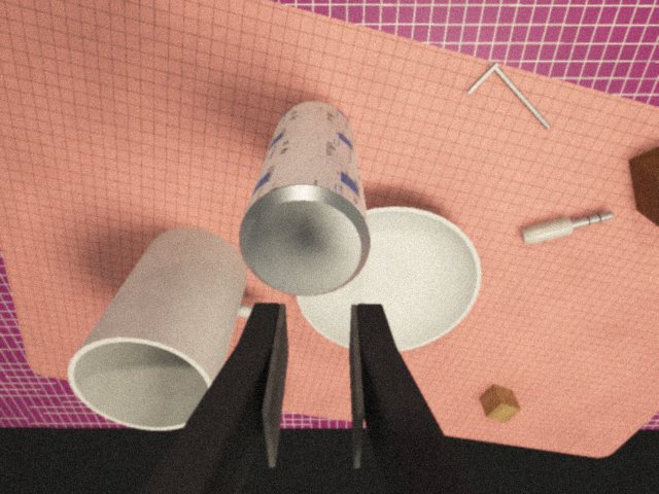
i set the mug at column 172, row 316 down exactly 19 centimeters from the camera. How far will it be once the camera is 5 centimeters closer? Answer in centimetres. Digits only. 14
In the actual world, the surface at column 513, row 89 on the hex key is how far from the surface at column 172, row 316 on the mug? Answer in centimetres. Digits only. 20
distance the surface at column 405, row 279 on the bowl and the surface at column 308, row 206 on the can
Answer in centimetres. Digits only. 16.2
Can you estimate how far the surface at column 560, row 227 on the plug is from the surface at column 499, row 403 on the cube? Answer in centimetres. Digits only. 15.3
